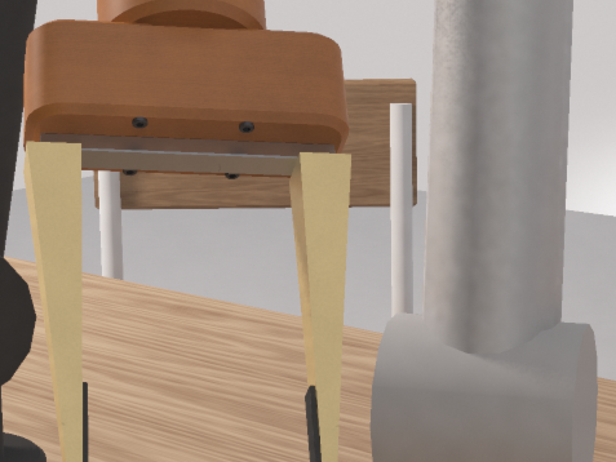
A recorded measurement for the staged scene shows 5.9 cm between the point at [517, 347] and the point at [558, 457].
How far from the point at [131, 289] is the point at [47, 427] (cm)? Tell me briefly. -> Straight line: 45.3 cm.
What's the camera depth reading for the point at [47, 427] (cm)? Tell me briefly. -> 133.3 cm.
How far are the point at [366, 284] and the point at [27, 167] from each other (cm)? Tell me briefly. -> Straight line: 430.5 cm.
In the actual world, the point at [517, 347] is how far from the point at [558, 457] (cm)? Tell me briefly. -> Straight line: 5.9 cm.
